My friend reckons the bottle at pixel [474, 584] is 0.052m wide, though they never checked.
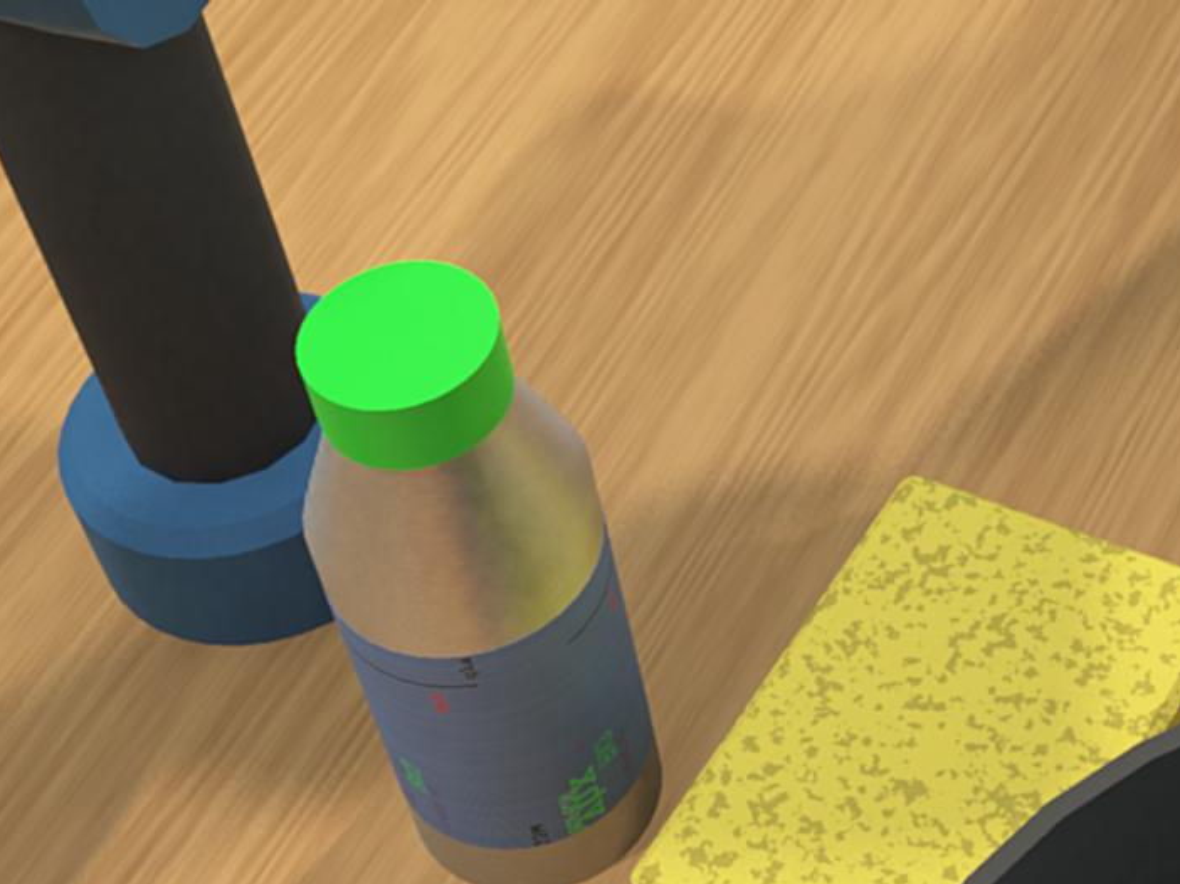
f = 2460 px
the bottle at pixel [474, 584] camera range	0.367m
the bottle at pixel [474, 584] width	0.044m
